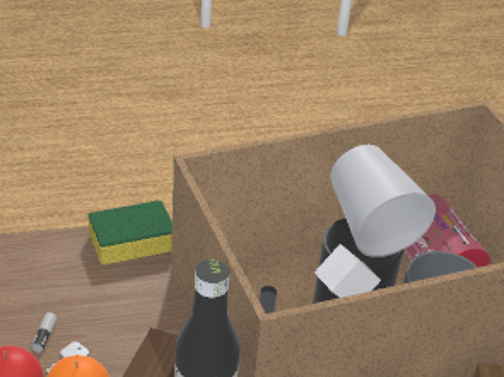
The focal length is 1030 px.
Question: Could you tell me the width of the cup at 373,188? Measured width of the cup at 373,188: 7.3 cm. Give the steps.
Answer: Physical size = 7.3 cm (from the question)
No estimate is needed, so the answer is 7.3 cm.
